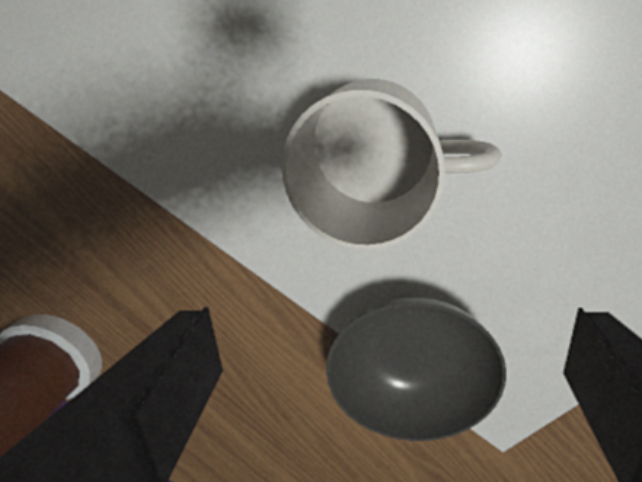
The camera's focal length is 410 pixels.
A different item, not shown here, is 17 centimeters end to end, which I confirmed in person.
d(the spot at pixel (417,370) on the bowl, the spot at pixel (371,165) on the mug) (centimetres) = 19.8
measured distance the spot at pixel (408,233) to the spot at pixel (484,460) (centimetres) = 31.8
